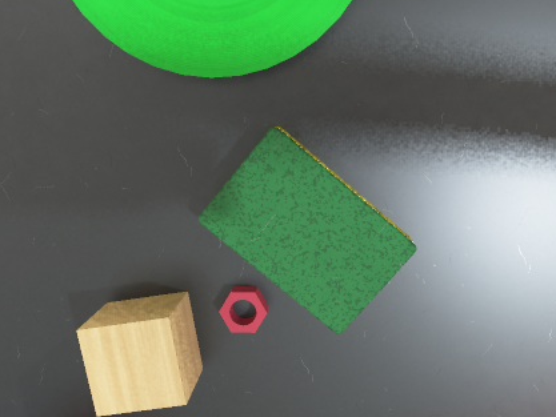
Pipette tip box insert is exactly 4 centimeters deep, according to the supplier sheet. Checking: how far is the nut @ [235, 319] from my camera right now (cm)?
39.8 centimeters
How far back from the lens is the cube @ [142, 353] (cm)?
35.8 centimeters
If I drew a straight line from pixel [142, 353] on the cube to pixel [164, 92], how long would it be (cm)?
15.3 centimeters
